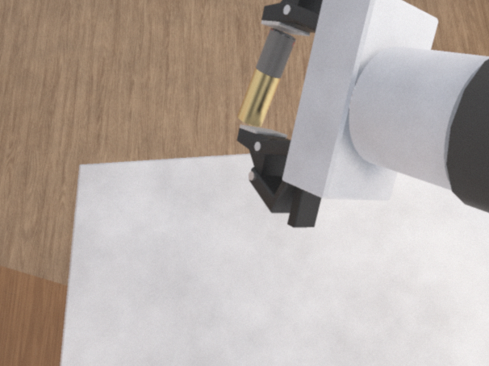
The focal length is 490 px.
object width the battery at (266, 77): 0.5 inches
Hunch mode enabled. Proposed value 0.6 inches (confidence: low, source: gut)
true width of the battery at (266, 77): 0.5 inches
